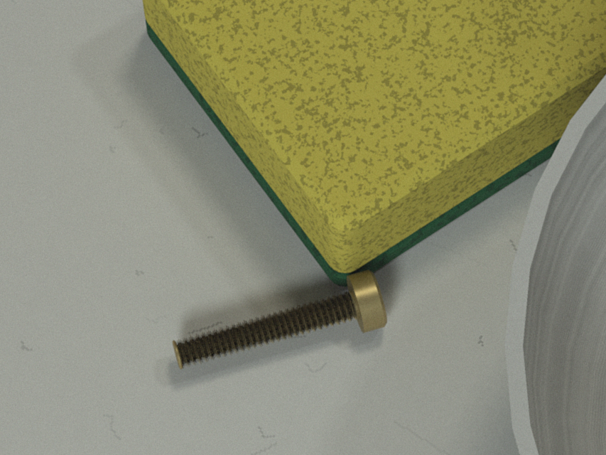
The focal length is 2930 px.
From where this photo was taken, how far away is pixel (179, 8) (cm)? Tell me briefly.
Around 56 centimetres.
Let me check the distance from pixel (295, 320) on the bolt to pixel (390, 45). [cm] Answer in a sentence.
My estimate is 5.5 centimetres.
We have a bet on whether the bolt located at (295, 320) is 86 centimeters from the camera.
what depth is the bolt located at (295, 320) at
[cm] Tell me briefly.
Somewhere near 55.9 centimetres.
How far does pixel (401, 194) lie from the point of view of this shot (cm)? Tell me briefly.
Close to 54.5 centimetres.
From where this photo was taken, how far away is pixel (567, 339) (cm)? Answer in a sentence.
Its depth is about 52.2 centimetres.
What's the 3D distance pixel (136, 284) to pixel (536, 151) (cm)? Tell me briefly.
Around 8.2 centimetres, point to point.
